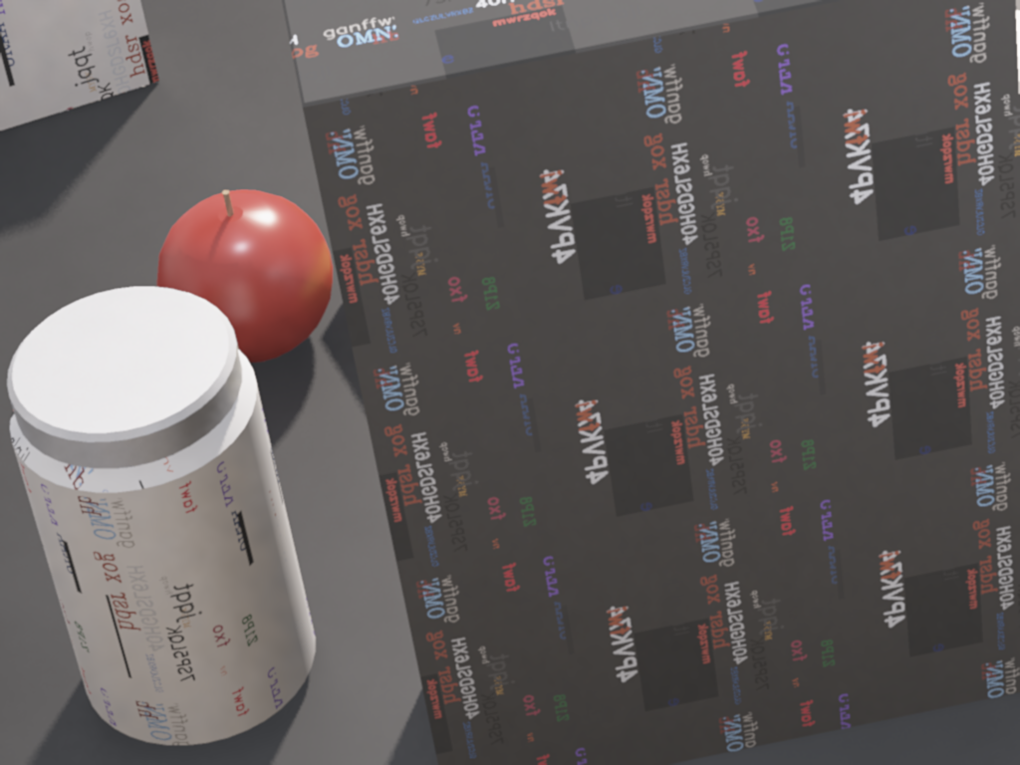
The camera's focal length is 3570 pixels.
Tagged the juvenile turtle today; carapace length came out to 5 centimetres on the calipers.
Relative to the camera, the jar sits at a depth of 109 centimetres.
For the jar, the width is 8 centimetres.
